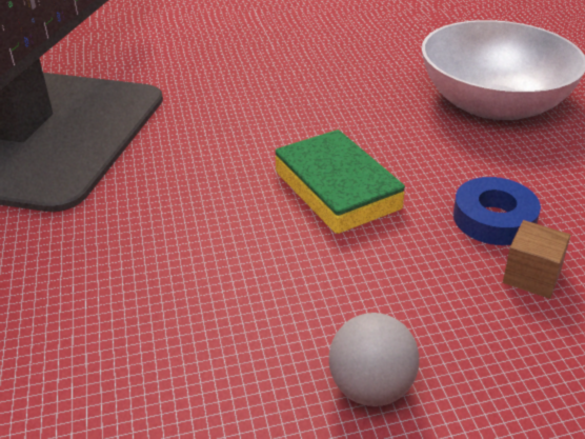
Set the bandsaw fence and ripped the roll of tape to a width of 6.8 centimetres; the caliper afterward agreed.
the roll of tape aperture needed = 6.8 centimetres
